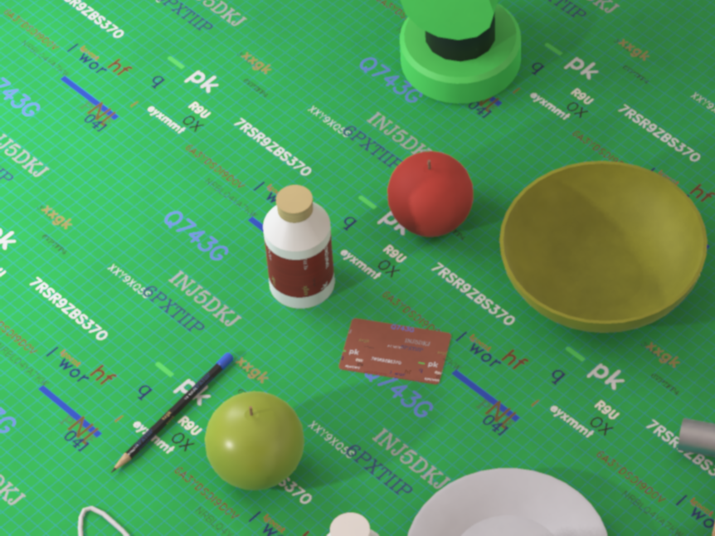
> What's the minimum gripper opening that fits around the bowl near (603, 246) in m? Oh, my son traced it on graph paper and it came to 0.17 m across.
0.17
